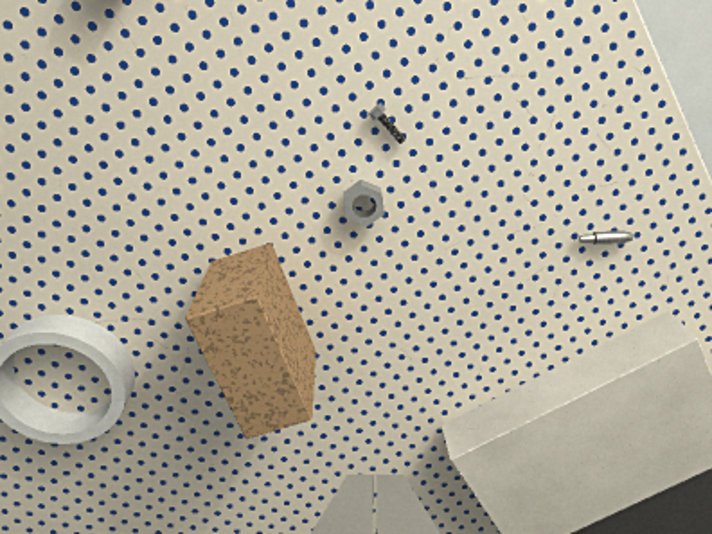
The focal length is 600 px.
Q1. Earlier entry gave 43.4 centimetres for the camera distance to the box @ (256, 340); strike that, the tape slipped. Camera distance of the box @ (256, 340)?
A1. Around 36.1 centimetres.

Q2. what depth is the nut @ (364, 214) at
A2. 40.9 centimetres from the camera.

